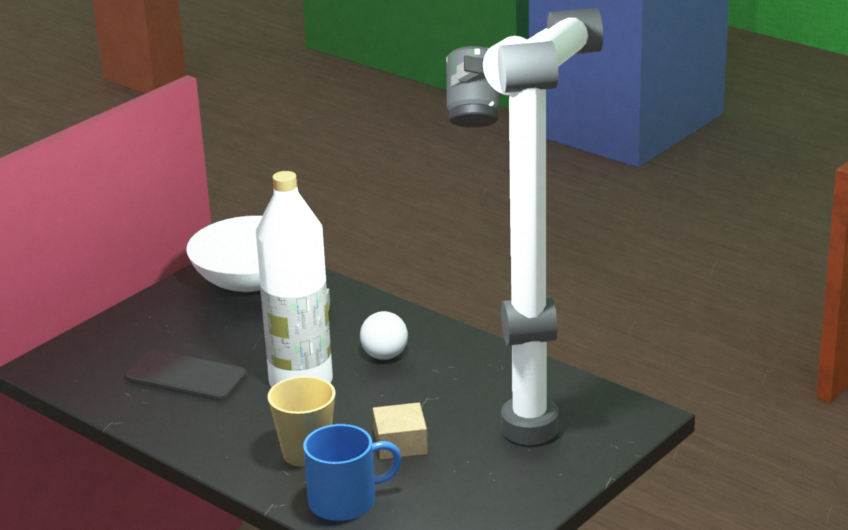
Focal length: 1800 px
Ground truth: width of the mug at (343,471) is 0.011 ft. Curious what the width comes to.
It looks closer to 0.4 ft, so I'd double-check that 0.011 ft.
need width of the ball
0.2 ft.
